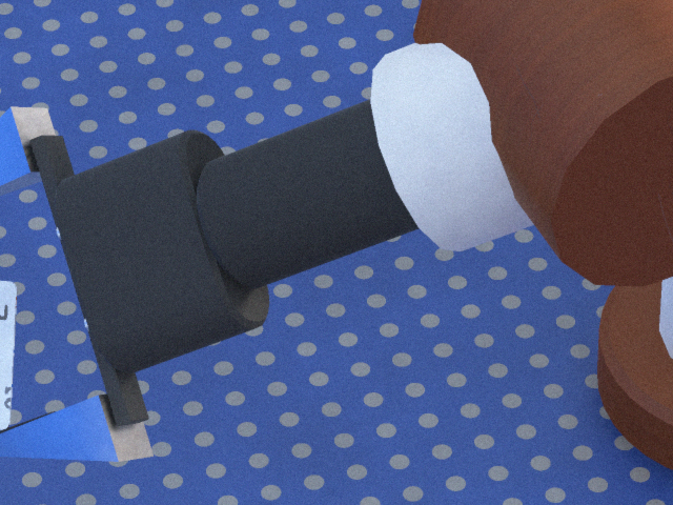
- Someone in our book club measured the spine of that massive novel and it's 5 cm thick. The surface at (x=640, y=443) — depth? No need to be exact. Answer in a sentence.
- Along the camera's viewing axis, the surface at (x=640, y=443) is 146 cm out.
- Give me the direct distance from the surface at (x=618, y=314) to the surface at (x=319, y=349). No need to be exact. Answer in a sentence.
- The 3D distance between the surface at (x=618, y=314) and the surface at (x=319, y=349) comes to 13 cm.
